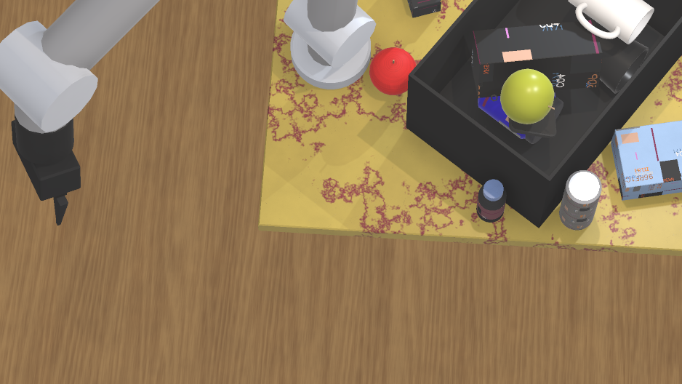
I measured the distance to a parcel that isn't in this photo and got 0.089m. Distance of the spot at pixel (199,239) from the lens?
4.36m
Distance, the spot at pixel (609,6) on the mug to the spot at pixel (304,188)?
0.54m
